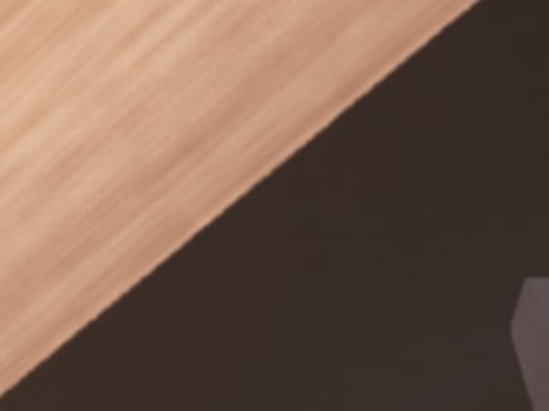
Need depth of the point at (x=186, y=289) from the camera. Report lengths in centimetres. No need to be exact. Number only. 75
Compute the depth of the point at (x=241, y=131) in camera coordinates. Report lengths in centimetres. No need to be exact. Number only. 41
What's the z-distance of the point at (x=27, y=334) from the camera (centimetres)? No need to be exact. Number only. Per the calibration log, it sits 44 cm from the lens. 44
